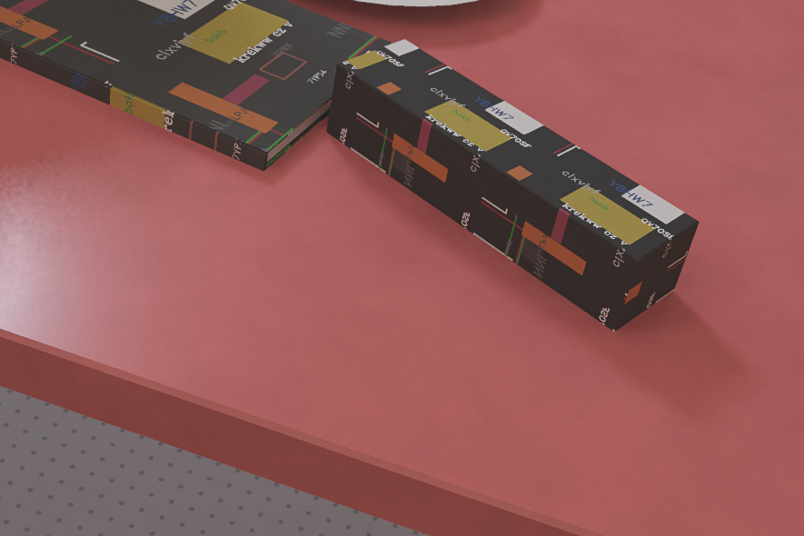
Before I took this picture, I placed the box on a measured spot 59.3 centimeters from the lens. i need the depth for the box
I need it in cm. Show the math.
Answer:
Depth ~ 59.3 cm (given)
So the depth is 59.3 cm.
